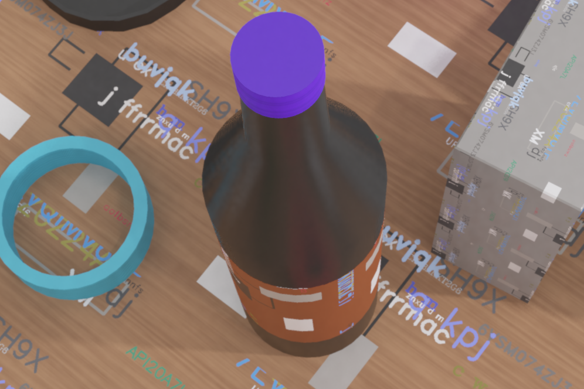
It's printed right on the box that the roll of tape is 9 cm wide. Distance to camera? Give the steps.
Actual size ≈ 9.0 cm, as given
Edge pixels: (15, 159), (130, 274)
Apparent size = √((130 − 15)² + (274 − 159)²) = 163 px
Focal length ≈ 1190 px
Depth = focal length × actual size ÷ apparent size = 1190 × 9.0 ÷ 163 = 65.7 cm
